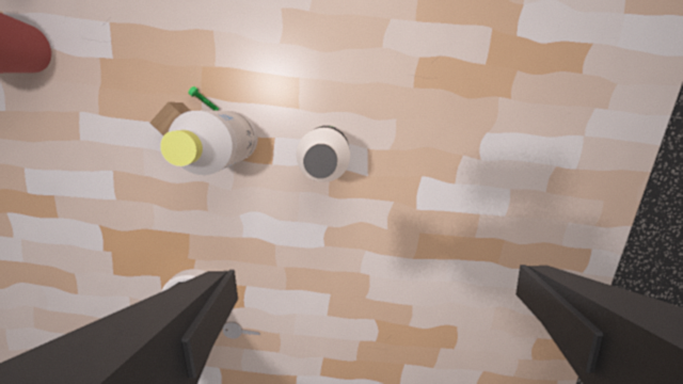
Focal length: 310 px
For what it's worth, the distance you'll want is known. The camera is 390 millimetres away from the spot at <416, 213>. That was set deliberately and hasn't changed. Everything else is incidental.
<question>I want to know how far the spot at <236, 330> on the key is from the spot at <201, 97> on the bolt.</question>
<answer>304 millimetres</answer>
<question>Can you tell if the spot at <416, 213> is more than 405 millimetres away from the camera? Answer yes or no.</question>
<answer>no</answer>
